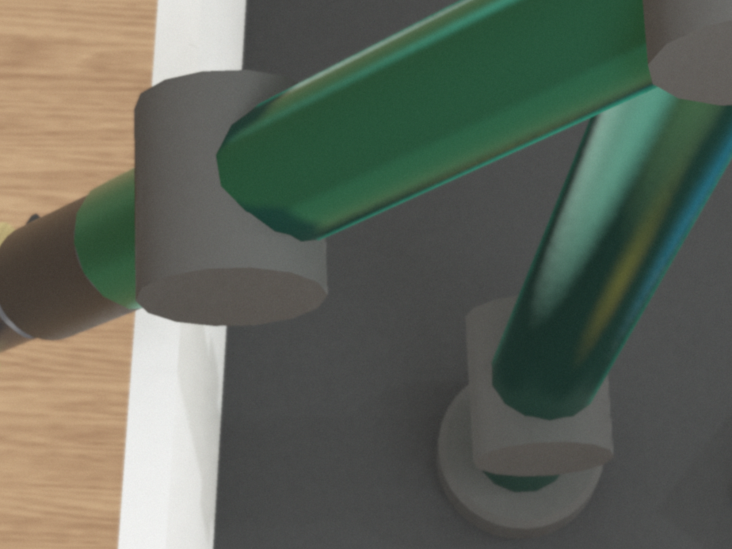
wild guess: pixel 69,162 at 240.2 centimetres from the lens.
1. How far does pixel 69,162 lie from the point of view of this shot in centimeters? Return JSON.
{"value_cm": 228.1}
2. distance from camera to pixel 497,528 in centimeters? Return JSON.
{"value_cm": 133.7}
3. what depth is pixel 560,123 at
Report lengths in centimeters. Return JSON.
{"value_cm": 79.8}
